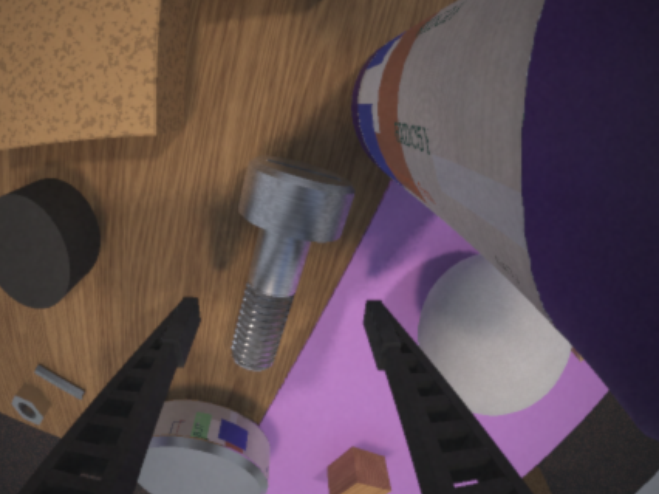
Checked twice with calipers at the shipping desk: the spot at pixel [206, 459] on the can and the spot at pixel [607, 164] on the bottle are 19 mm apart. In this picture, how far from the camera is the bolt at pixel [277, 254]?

12.2 centimeters.

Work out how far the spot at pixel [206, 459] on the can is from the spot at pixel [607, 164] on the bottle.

That 19 mm doesn't fit this picture. I'd estimate 19 centimeters.

